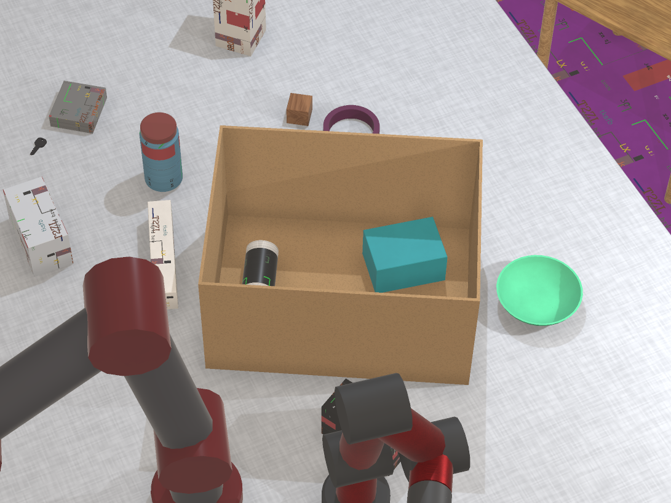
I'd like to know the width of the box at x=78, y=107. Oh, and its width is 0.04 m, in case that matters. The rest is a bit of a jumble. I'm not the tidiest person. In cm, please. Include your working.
Physical size ≈ 4.0 cm, as given
So the width is 4.0 cm.
